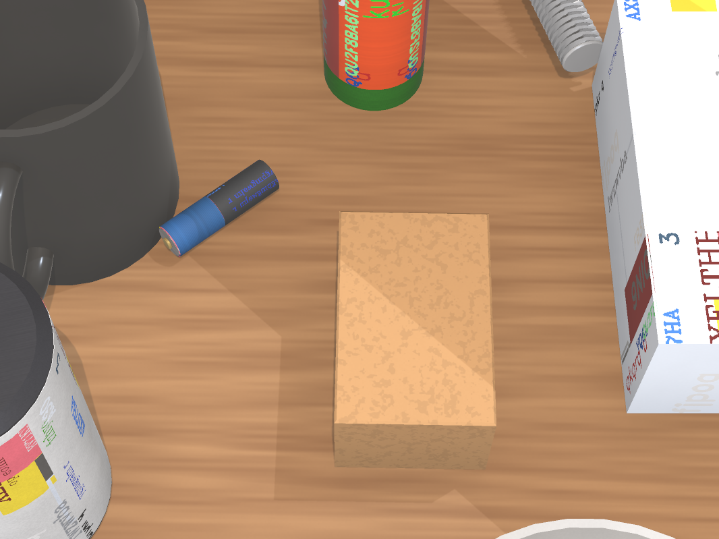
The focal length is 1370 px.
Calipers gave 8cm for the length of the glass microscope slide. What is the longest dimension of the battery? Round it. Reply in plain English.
The overall length of the battery works out to 5cm.
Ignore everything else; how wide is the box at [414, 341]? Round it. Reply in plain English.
For the box at [414, 341], the width is 5cm.
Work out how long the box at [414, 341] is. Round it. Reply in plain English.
The overall length of the box at [414, 341] works out to 9cm.
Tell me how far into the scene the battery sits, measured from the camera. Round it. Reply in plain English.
The camera is separated from the battery by 54cm.
